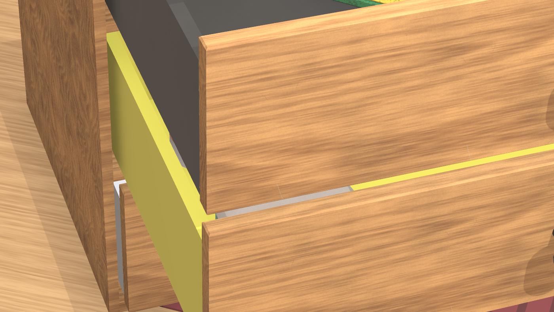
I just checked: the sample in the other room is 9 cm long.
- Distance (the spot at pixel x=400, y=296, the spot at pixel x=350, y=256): 5 cm.
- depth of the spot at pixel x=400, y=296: 94.4 cm.
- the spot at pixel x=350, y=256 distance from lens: 91.1 cm.
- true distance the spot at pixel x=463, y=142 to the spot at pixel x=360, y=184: 17.8 cm.
